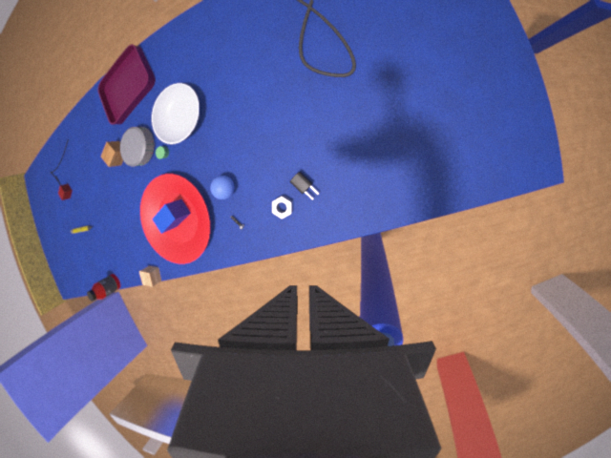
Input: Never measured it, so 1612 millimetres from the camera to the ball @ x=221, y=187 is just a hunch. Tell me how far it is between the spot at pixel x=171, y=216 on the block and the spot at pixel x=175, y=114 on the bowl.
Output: Approximately 205 millimetres.
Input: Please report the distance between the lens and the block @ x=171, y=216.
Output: Approximately 449 millimetres.
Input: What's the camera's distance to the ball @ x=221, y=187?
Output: Approximately 432 millimetres.
